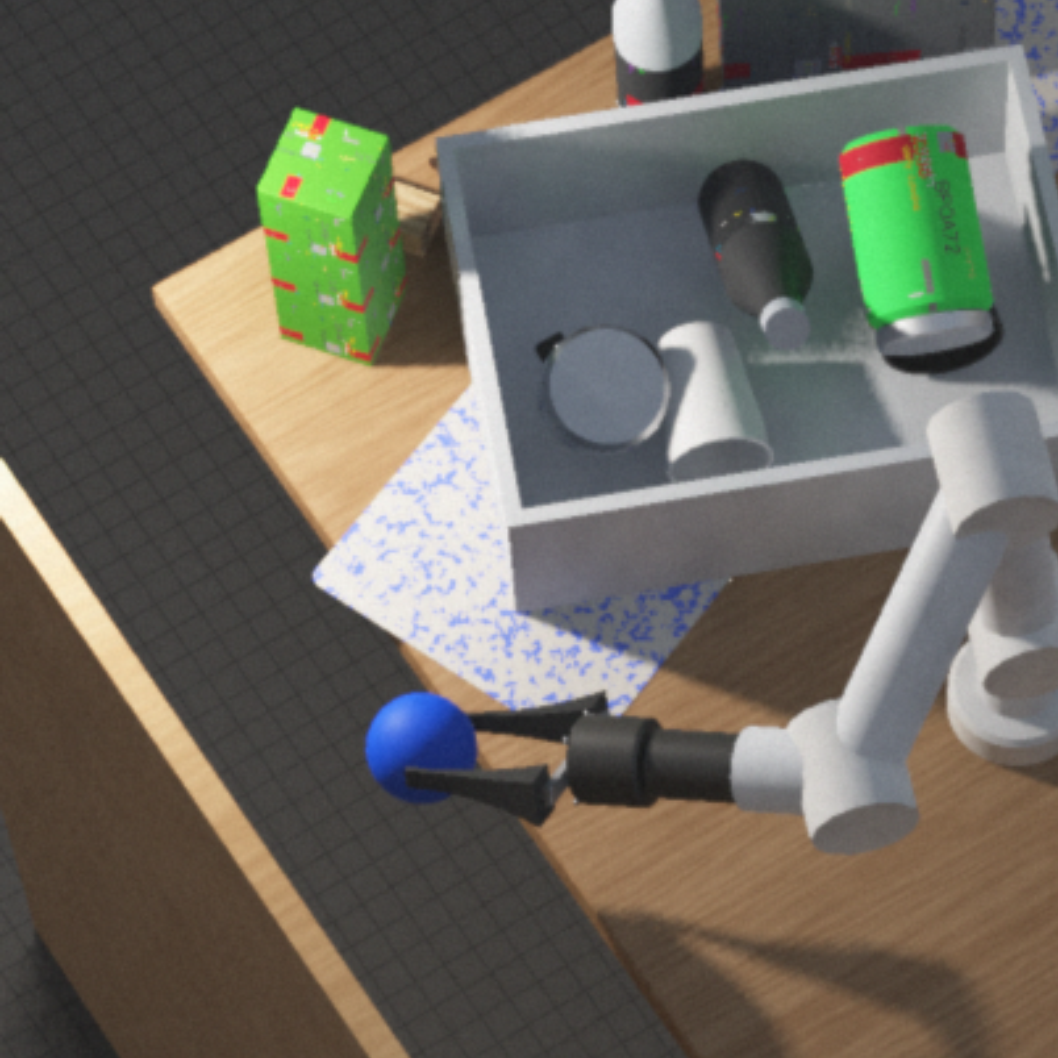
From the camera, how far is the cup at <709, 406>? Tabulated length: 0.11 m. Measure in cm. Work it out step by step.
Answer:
Actual span ≈ 11.0 cm (from the question)
Endpoints: (697, 322), (722, 475)
Apparent span = √((722 − 697)² + (475 − 322)²) = 155 px
Focal length ≈ 5980 px
Distance = focal length × actual span ÷ apparent span = 5980 × 11.0 ÷ 155 = 424.4 cm
